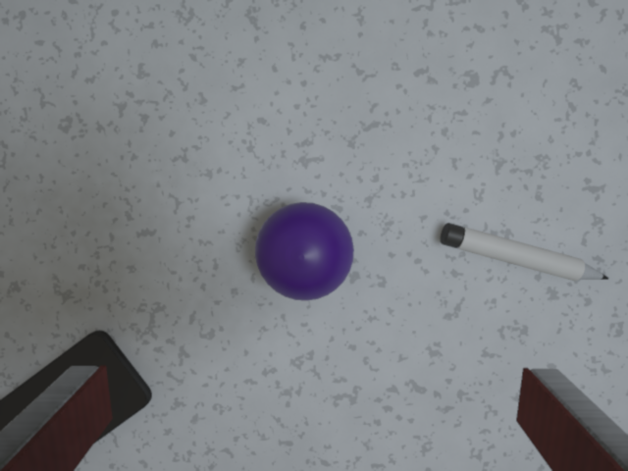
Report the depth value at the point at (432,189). Maybe 30.8 cm.
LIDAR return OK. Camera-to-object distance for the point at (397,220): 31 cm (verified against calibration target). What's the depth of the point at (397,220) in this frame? 31 cm from the camera.
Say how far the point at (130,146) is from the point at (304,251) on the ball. 16.8 cm
